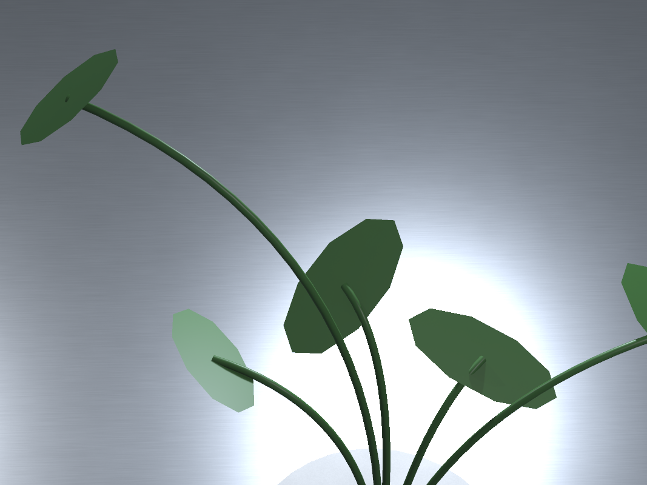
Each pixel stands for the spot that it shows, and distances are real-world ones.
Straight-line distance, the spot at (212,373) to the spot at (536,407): 16.6 centimetres.
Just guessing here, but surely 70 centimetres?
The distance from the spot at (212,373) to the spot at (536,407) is 16.6 centimetres.
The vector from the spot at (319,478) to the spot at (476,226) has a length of 33.4 centimetres.
